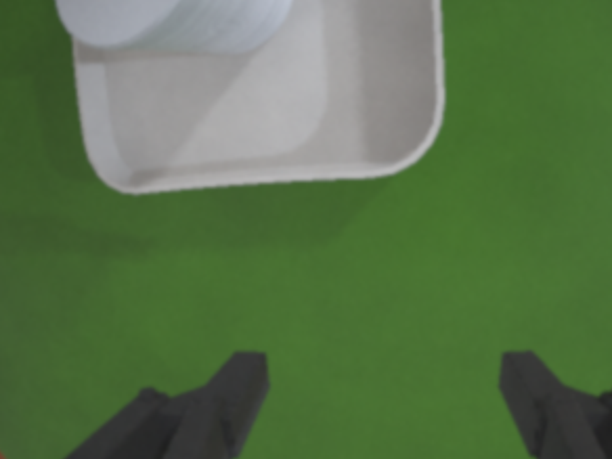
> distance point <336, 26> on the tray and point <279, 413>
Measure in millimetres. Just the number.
188
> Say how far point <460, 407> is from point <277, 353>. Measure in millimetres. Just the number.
93
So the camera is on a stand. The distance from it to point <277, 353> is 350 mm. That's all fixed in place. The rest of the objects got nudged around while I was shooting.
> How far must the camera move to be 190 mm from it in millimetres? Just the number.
160
